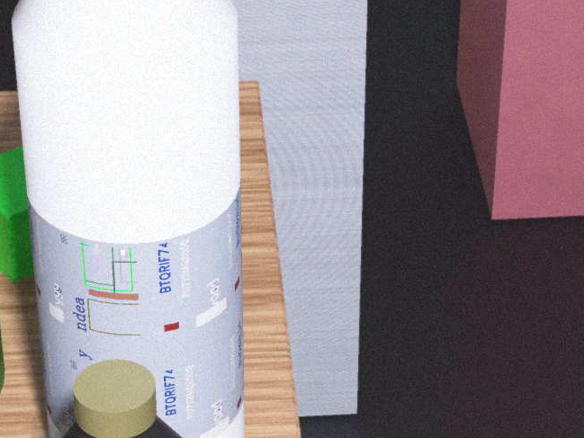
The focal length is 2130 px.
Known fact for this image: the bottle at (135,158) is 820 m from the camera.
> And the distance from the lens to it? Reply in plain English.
820 m can't be right. It looks like about 818 mm.
